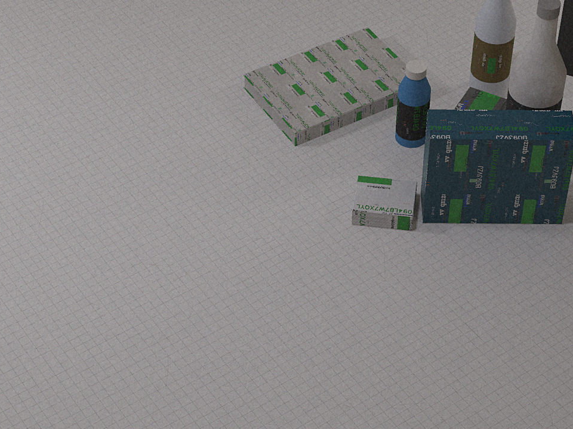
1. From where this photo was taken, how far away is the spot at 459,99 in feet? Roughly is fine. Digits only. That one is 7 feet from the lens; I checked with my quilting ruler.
7
